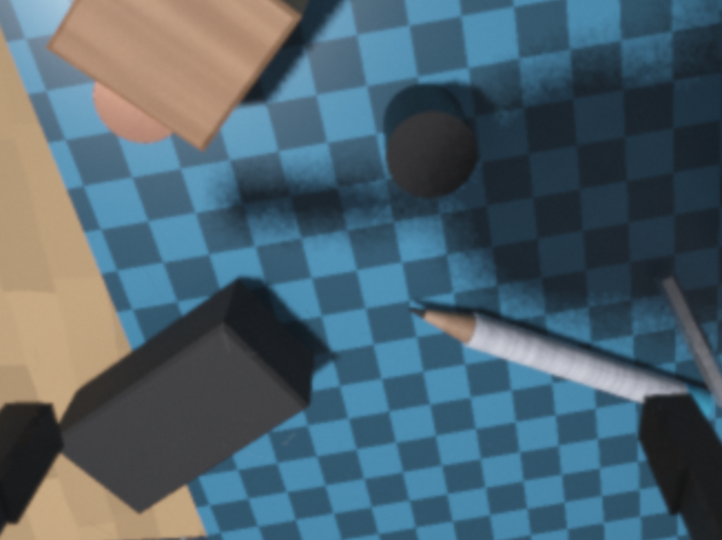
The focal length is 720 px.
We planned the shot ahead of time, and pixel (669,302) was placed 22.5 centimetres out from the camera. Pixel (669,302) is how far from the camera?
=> Using the given value, 22.5 centimetres.
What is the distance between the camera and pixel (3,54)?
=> Depth: 19.3 centimetres.
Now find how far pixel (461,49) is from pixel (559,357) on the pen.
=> 10.2 centimetres
